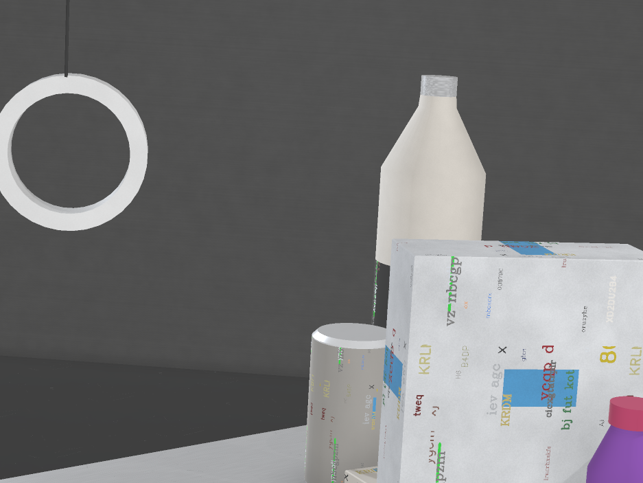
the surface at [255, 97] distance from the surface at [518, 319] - 319 cm
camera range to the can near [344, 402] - 106 cm
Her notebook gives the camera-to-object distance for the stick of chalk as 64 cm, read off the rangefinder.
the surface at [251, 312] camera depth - 414 cm
